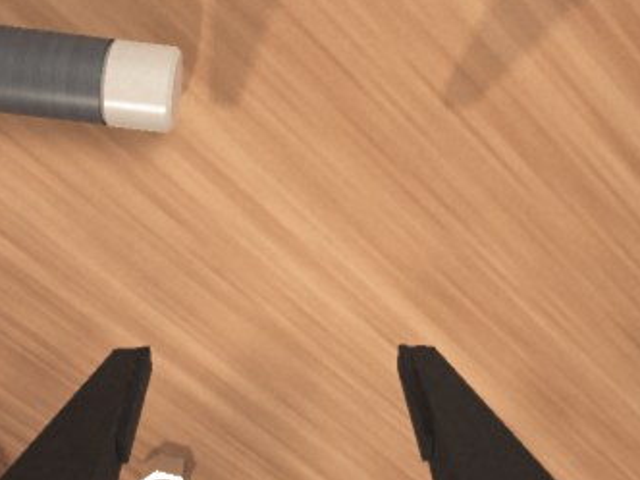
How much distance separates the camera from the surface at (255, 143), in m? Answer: Depth: 0.151 m.
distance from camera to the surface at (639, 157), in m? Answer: It's roughly 0.159 m from the lens.
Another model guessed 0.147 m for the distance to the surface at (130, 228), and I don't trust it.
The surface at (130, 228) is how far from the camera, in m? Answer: I'd say 0.16 m.
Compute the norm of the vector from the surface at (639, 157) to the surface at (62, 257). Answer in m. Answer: I get 0.141 m.
